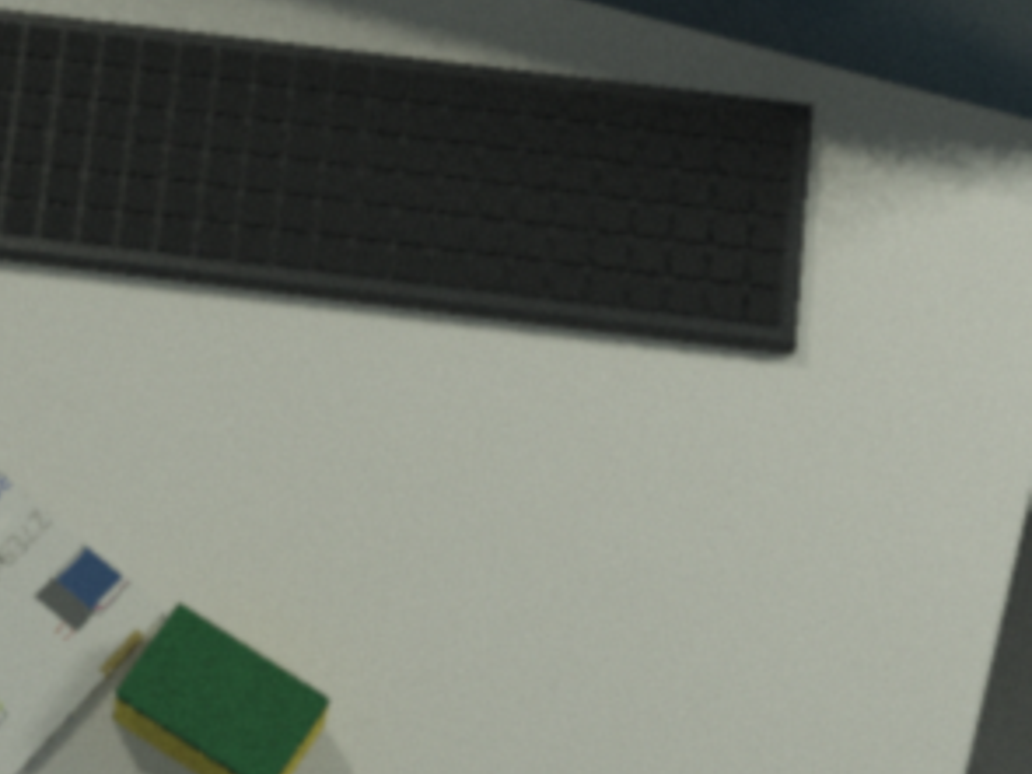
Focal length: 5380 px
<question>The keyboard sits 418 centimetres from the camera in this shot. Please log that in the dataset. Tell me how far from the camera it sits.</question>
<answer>418 centimetres</answer>
